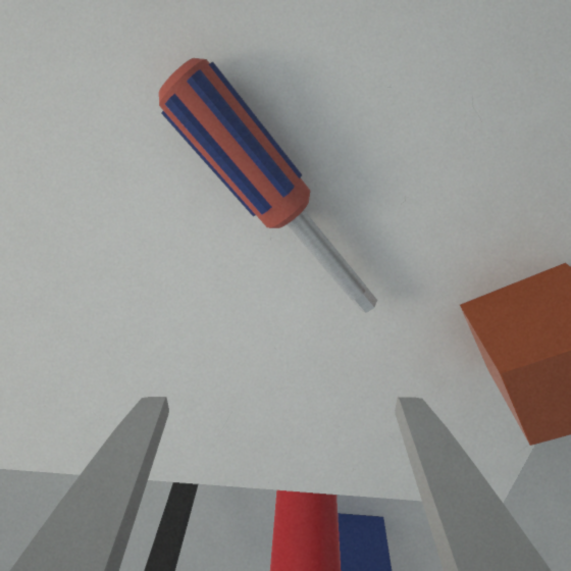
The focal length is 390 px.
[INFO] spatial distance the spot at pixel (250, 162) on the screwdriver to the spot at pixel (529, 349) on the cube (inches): 5.2
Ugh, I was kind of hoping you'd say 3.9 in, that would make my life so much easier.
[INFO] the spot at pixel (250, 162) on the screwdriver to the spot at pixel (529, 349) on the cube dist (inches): 5.2
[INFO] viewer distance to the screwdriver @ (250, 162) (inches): 5.6
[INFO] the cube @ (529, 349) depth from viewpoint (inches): 6.1
